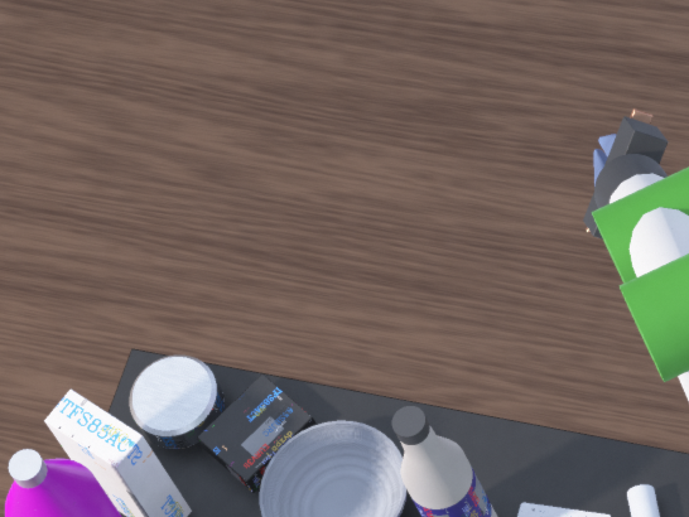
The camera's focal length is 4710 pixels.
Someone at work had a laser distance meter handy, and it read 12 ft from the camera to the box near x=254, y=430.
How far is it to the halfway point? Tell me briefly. Going by the figure you gave, it's 6 ft.
